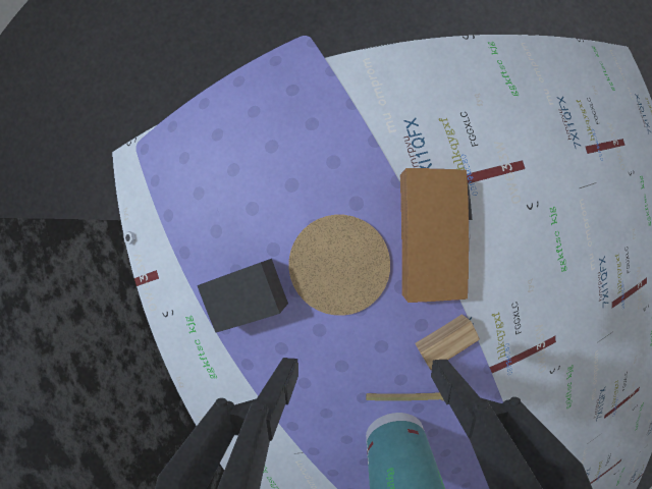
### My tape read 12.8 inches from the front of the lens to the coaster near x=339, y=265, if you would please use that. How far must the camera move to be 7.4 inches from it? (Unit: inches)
5.4 inches

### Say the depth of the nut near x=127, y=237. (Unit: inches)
~13.9 inches

